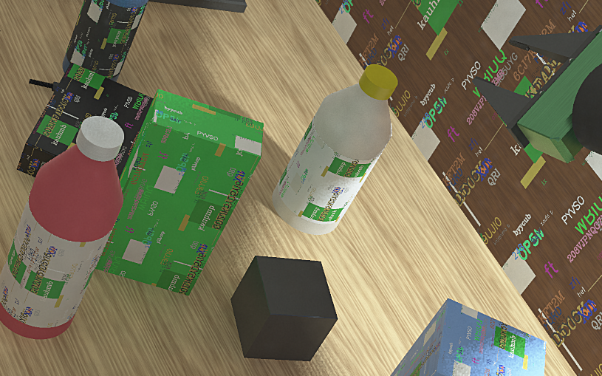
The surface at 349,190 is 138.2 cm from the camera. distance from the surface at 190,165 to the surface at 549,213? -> 46.8 cm
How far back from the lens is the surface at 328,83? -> 162.7 cm
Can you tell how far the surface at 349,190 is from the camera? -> 138.2 cm
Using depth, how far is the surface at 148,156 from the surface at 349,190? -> 29.3 cm
